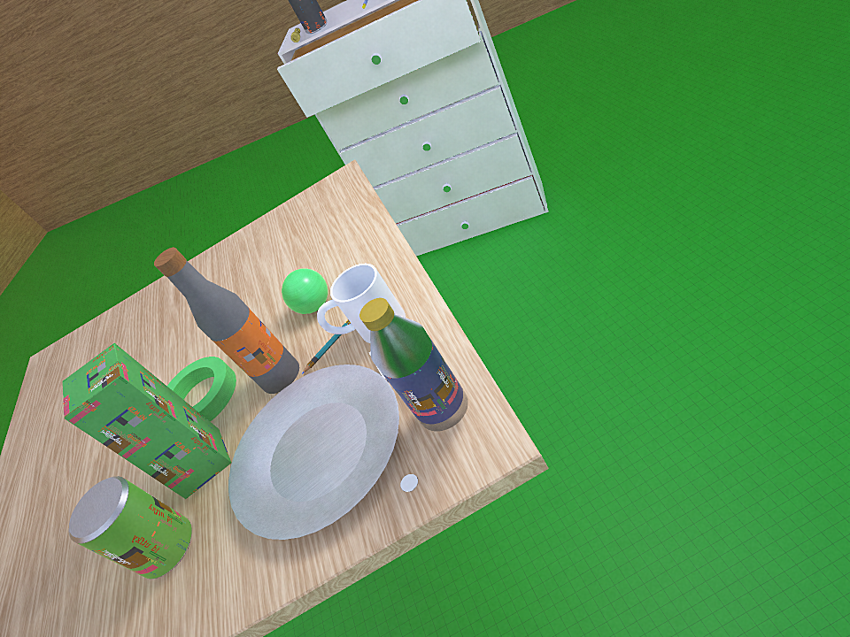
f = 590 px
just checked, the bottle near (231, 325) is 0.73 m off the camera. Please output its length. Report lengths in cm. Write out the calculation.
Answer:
Distance from the camera ≈ 73.0 cm (given)
Edge pixels: (160, 254), (290, 383)
Span in the image = √((290 − 160)² + (383 − 254)²) = 183 px
Physical span = distance from the camera × span in the image / focal length = 73.0 × 183 / 590 = 22.6 cm
